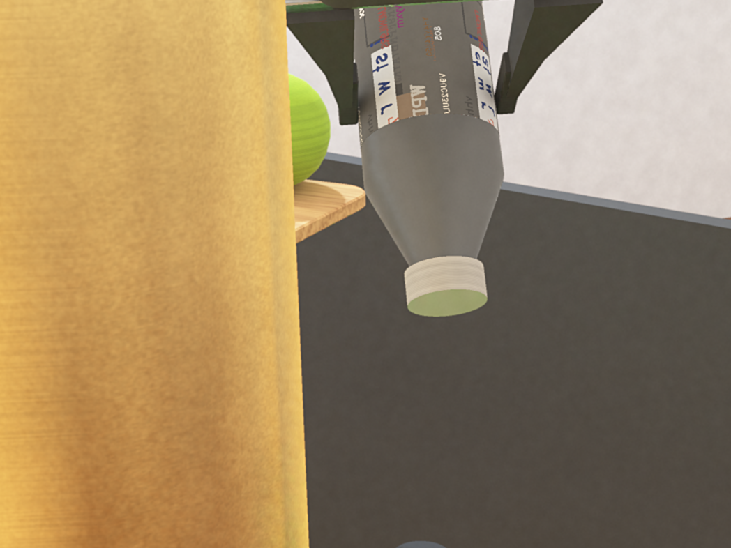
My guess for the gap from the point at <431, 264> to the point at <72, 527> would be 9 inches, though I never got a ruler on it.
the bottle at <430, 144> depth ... 20.7 inches.
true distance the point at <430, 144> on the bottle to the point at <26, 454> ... 12.7 inches.
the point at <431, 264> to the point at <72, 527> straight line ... 12.1 inches.
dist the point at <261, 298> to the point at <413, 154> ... 11.6 inches.
